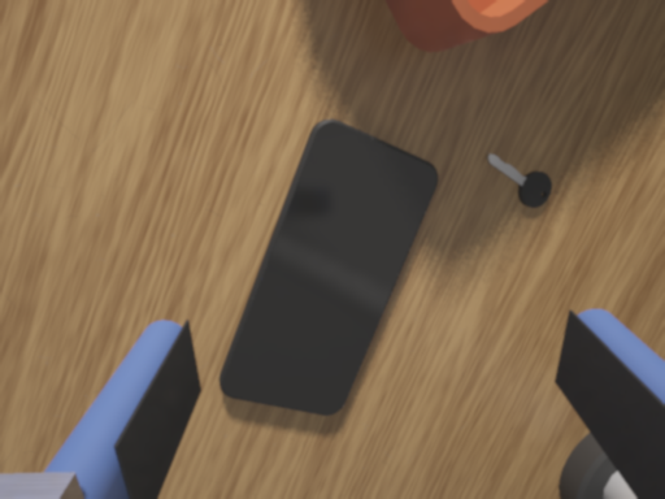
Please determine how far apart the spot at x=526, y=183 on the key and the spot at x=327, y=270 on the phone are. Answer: About 13.1 cm, straight-line.
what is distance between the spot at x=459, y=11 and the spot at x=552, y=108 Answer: The distance is about 11.3 cm.
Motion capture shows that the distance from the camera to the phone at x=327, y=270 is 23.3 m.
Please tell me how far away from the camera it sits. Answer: Roughly 23.3 cm. The 23.3 m figure must have the wrong number or unit.
